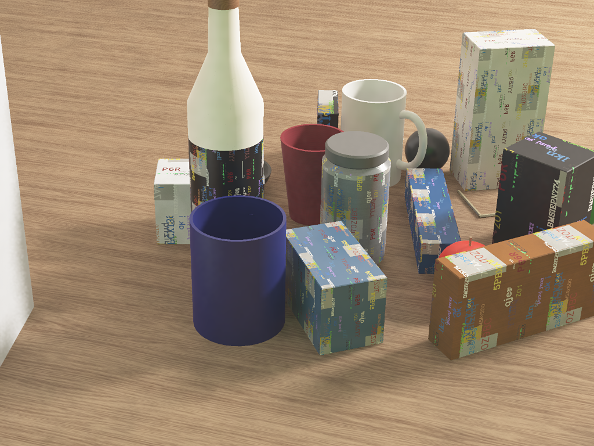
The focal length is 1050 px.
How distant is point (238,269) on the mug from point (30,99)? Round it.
70 cm.

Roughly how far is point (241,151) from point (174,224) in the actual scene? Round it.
16 cm.

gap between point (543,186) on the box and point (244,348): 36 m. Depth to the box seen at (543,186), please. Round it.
109 cm.

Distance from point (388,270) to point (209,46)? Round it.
31 cm.

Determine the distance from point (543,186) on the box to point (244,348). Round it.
That 36 m doesn't fit this picture. I'd estimate 36 cm.

